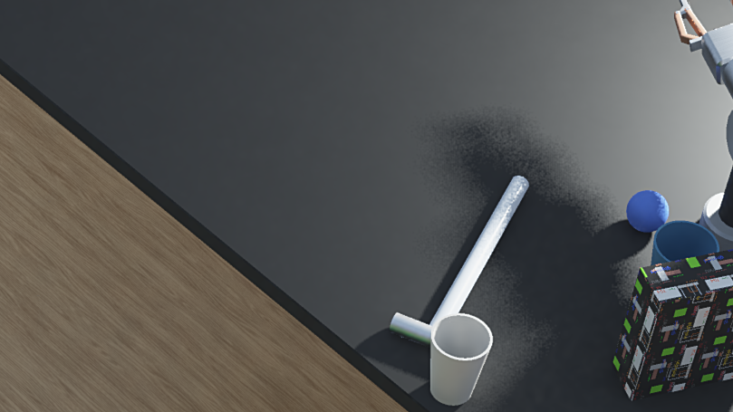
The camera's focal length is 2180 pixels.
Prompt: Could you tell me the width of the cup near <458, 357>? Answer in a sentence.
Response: The cup near <458, 357> measures 0.07m across.

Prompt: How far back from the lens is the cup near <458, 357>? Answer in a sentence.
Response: The cup near <458, 357> has a depth from the camera of 2.72m.

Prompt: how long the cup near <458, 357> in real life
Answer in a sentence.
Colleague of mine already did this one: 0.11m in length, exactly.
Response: The overall length of the cup near <458, 357> works out to 0.11m.

